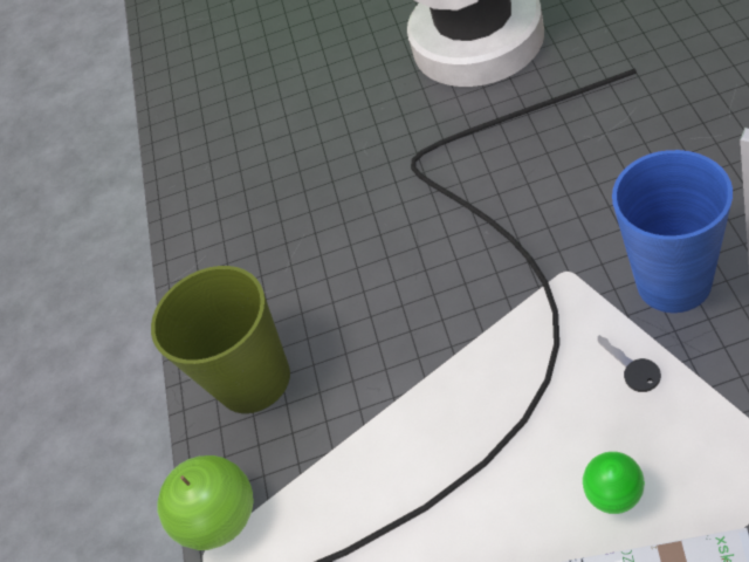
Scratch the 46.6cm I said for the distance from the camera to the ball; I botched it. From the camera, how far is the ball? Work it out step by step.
Actual span ≈ 3.9 cm
Opposite edges: (582, 482), (644, 482)
Span in pixels = 644 − 582 = 62 px
Focal length ≈ 980 px
Depth = focal length × actual span / span in pixels = 980 × 3.9 / 62 = 61.6 cm
